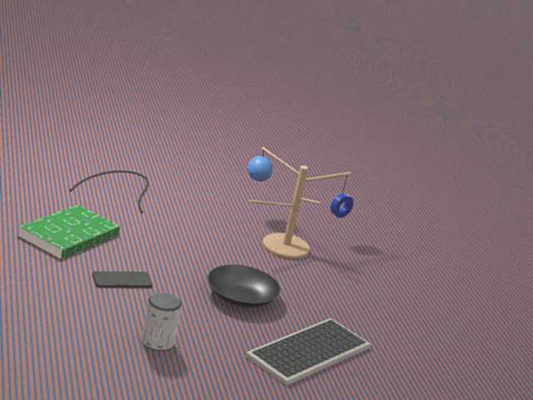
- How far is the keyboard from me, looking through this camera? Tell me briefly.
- Looks like 2.48 m.
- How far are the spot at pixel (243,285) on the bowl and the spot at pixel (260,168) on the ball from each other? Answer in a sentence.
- The distance is about 0.4 m.
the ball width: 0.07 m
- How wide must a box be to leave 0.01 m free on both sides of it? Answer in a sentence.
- It works out to 0.09 m.
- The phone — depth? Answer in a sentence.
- The depth is 2.65 m.
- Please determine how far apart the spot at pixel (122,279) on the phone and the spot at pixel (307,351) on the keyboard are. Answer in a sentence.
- I get 0.5 m.
